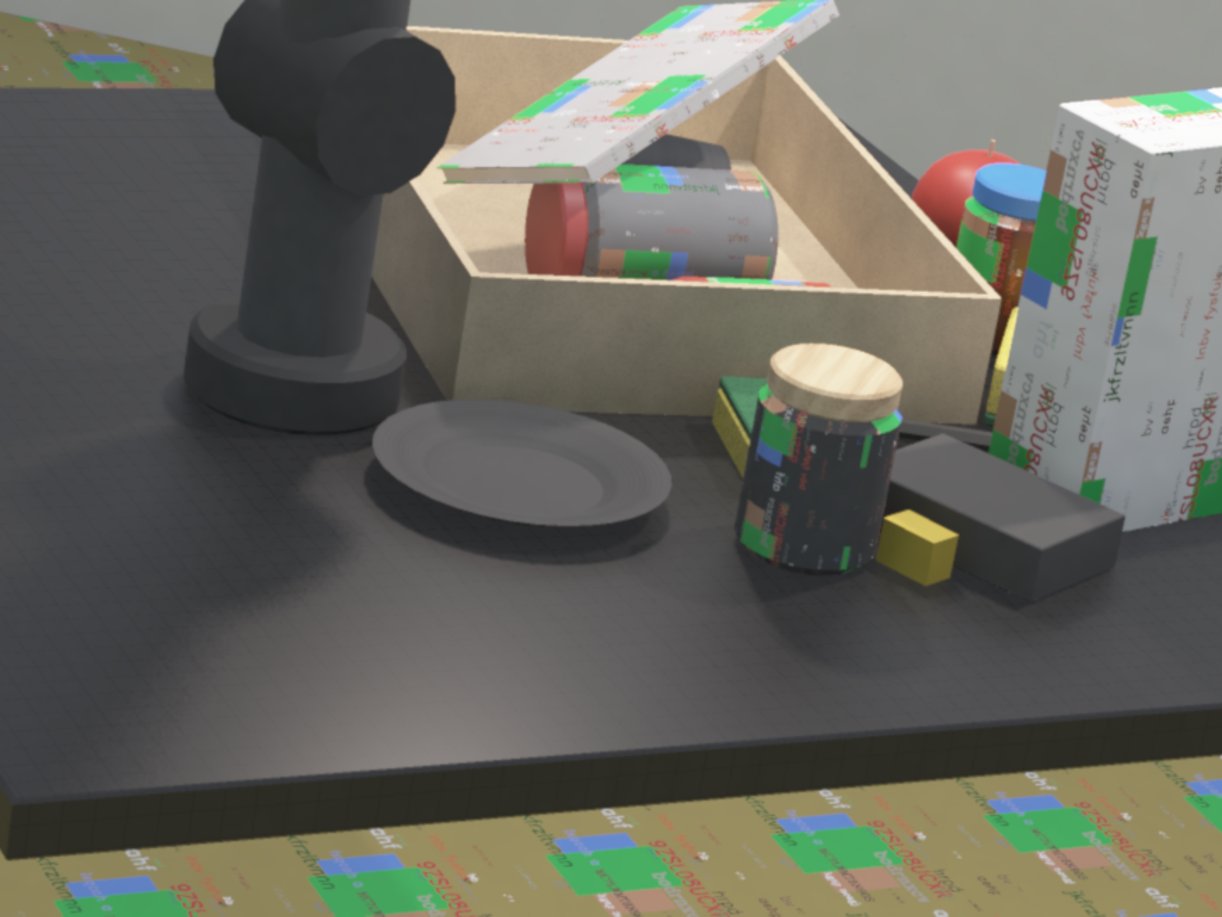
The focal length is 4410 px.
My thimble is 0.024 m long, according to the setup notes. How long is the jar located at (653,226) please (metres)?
about 0.14 m

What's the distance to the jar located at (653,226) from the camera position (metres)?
about 2.45 m

